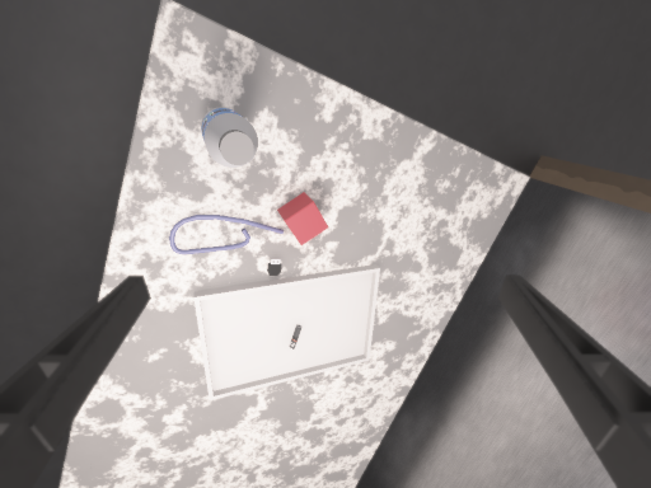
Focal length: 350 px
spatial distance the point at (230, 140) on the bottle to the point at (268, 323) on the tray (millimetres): 336
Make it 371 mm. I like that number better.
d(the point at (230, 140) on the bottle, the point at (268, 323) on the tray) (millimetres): 336
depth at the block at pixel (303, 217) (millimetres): 456
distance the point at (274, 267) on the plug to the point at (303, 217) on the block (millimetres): 102
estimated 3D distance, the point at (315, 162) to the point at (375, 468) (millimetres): 893
